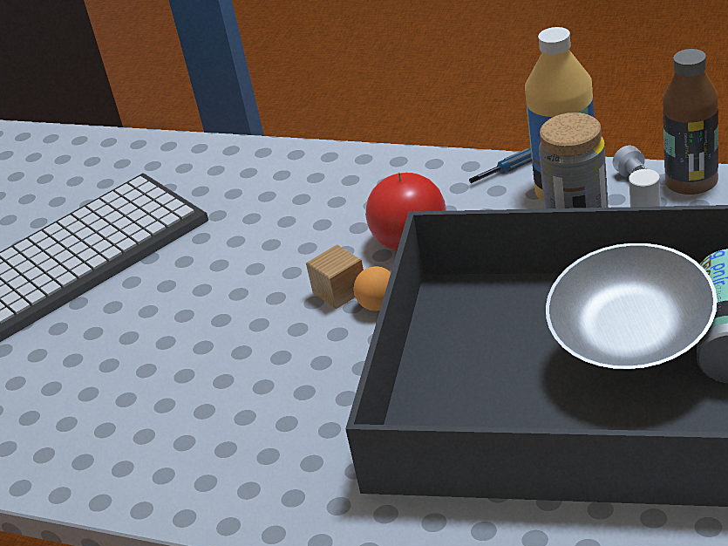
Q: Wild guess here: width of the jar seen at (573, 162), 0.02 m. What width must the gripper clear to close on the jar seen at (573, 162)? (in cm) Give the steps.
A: Depth ≈ 132.0 cm
Edge pixels: (539, 163), (604, 159)
Size in pixels = √((604 − 539)² + (163 − 159)²) = 65 px
Focal length ≈ 1400 px
Real size = depth × size in pixels / focal length = 132.0 × 65 / 1400 = 6.1 cm
